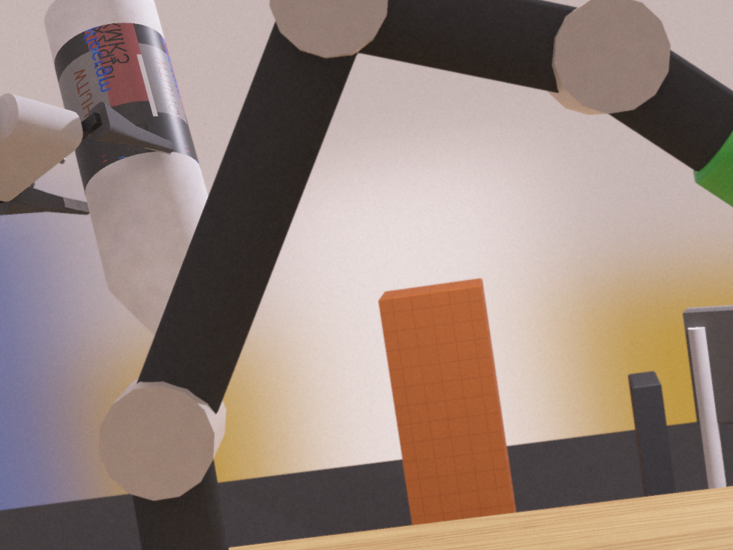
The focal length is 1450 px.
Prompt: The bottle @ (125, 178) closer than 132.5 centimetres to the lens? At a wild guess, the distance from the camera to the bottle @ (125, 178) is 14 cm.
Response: yes

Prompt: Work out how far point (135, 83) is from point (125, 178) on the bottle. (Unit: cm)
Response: around 8 centimetres

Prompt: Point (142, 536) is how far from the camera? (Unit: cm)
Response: around 71 centimetres

